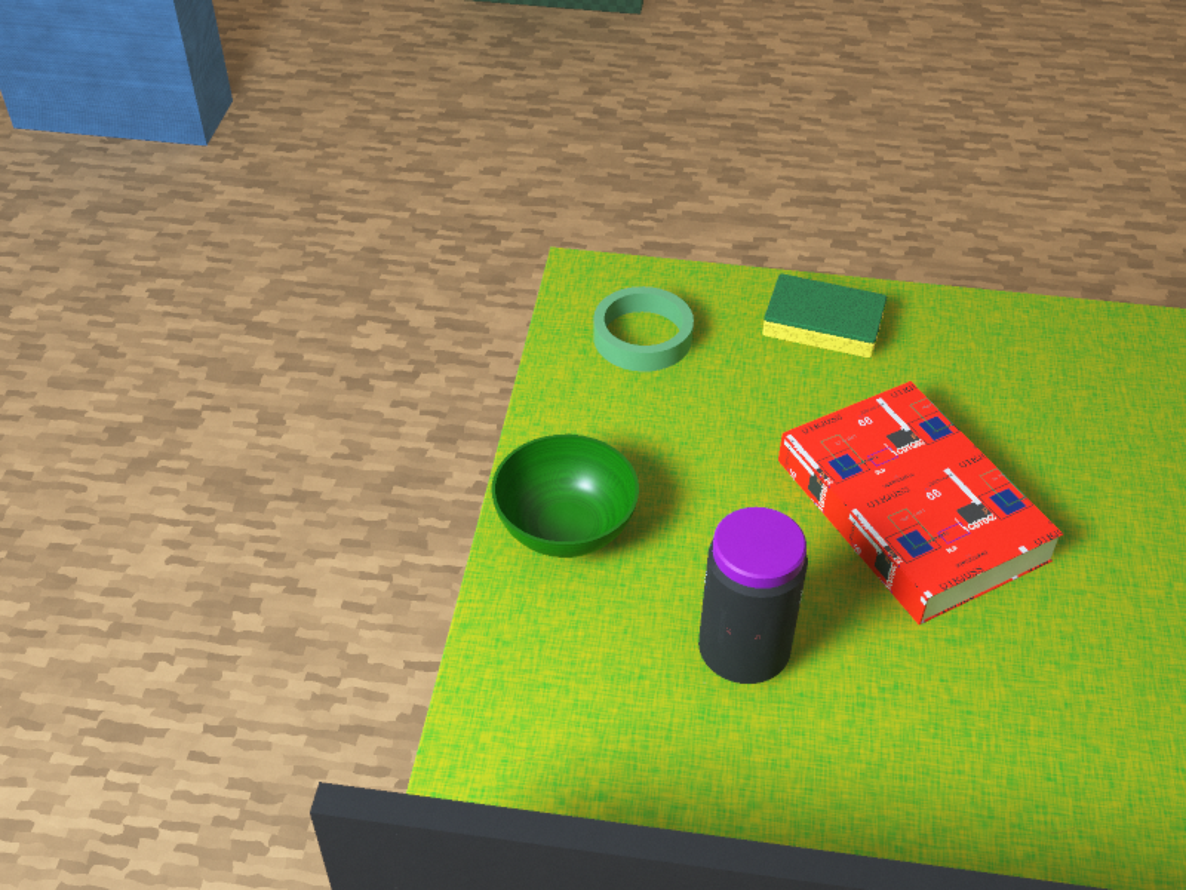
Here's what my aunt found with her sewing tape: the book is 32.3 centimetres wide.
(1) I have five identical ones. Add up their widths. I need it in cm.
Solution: 161.5 centimetres.
